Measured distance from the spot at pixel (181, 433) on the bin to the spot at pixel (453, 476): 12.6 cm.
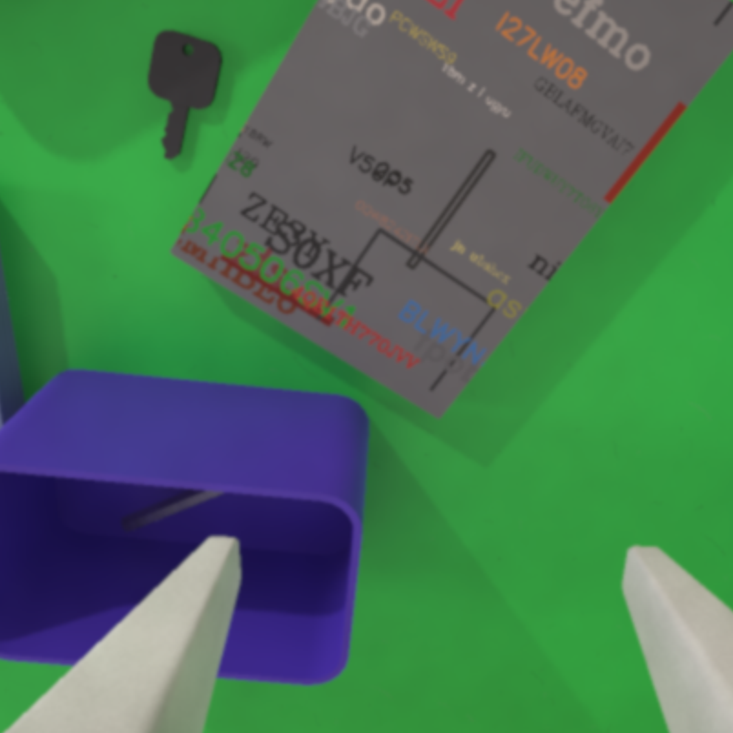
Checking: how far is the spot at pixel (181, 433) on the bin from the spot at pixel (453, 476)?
12.6 cm.
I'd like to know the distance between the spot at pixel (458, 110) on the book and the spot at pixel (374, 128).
About 3.1 cm.
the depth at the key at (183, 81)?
About 26.7 cm.
